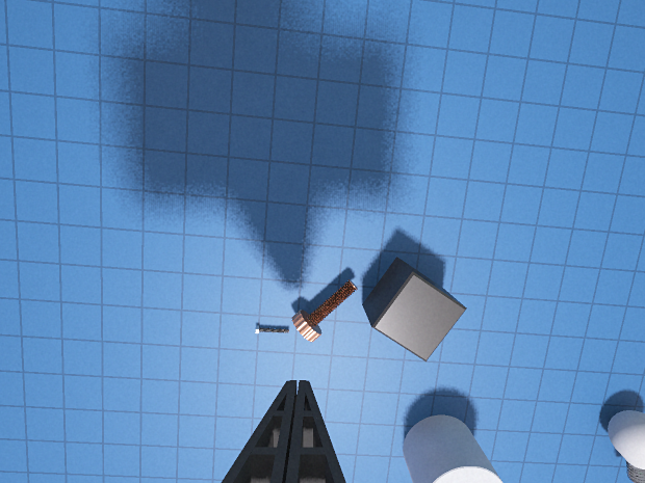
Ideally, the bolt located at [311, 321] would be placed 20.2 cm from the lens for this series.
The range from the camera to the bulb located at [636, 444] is 23.4 cm.
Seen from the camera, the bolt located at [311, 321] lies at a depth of 22.4 cm.
